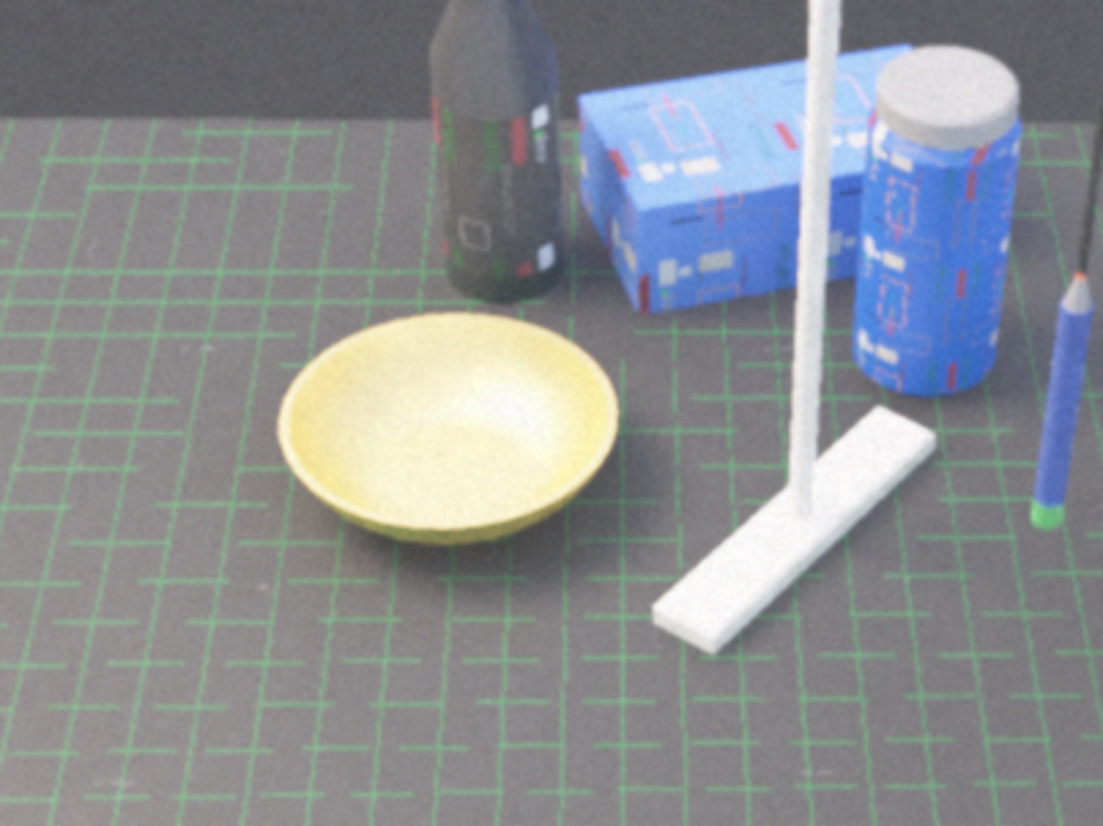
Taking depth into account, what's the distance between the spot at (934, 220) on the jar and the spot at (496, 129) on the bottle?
Around 19.9 centimetres.
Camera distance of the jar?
The jar sits about 103.1 centimetres away.
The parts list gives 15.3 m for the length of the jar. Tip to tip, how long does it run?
It looks closer to 15.3 centimetres, so I'd double-check that 15.3 m.
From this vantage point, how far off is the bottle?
The depth is 107.4 centimetres.
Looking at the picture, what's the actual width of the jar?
It's about 6.3 centimetres across.
